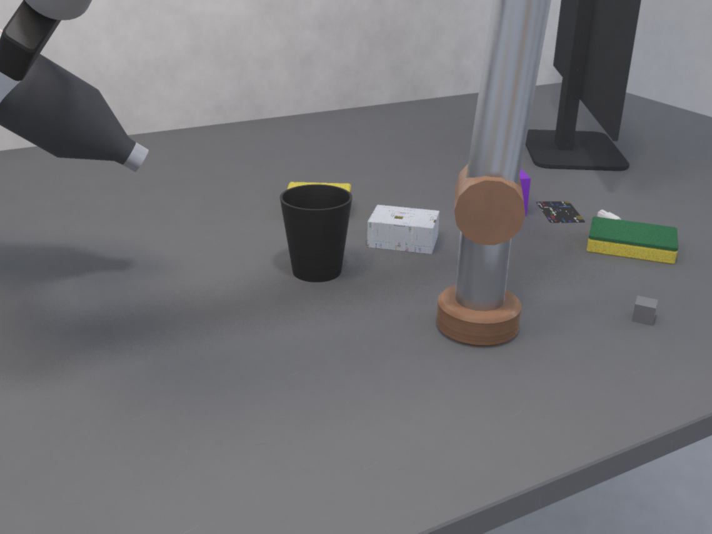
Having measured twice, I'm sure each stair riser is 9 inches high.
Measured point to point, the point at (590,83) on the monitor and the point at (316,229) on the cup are 26 inches apart.
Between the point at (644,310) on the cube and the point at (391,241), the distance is 13 inches.
